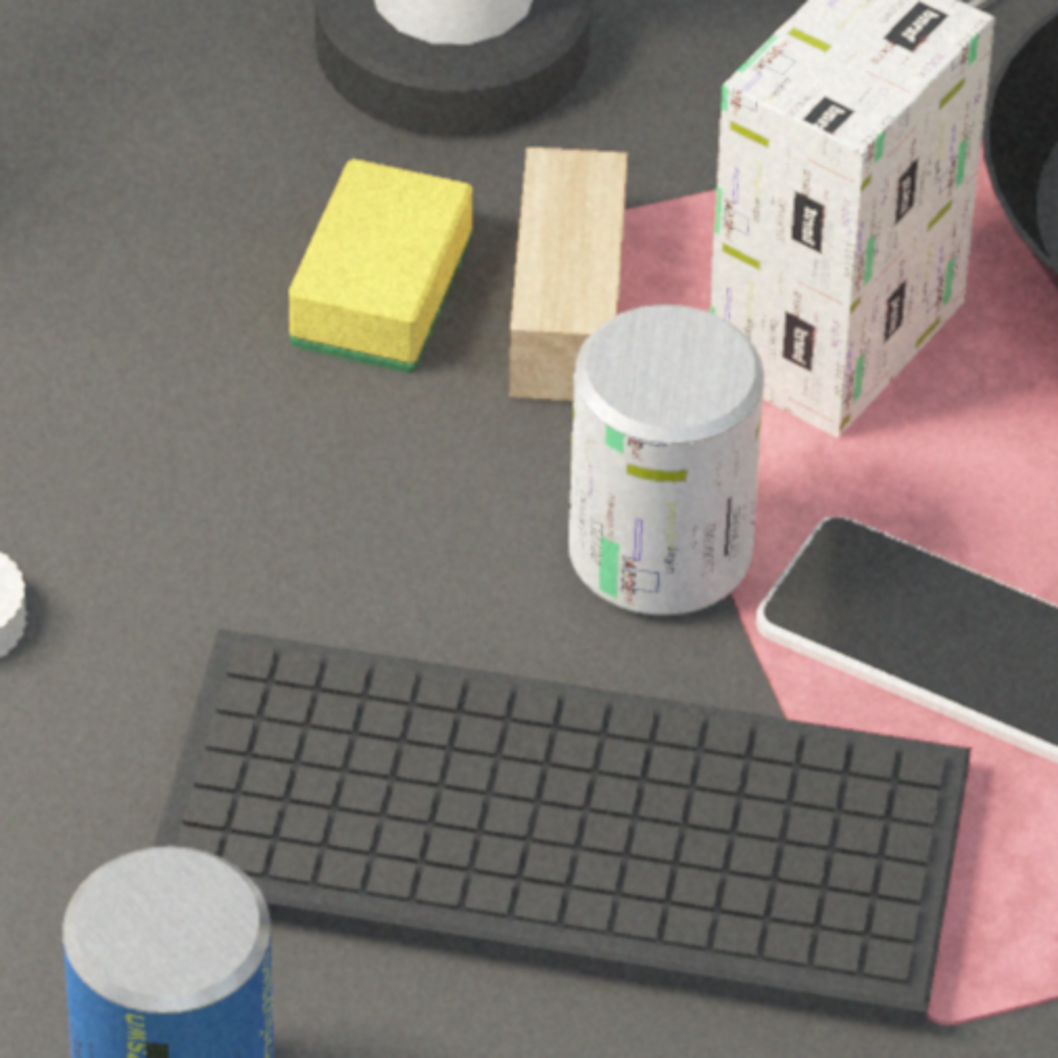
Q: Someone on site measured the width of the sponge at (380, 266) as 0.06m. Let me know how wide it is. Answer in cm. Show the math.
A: True span ~ 6.0 cm (given)
No estimate is needed, so the answer is 6.0 cm.
